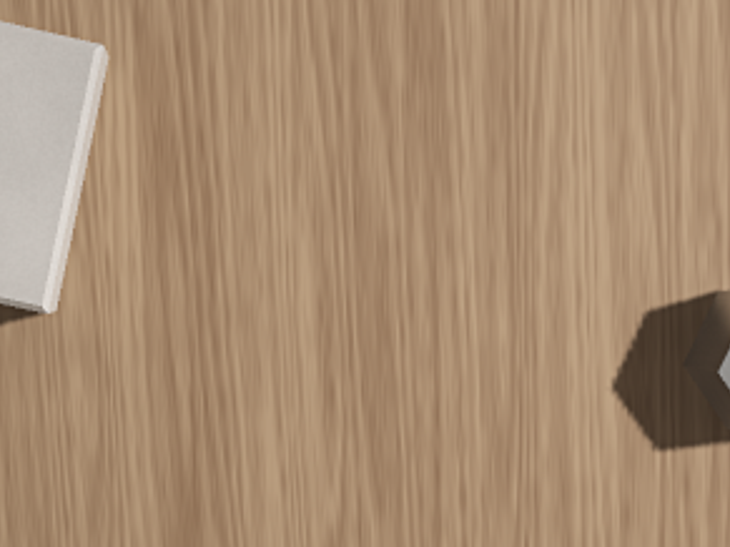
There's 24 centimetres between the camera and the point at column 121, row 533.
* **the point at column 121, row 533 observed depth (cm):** 24
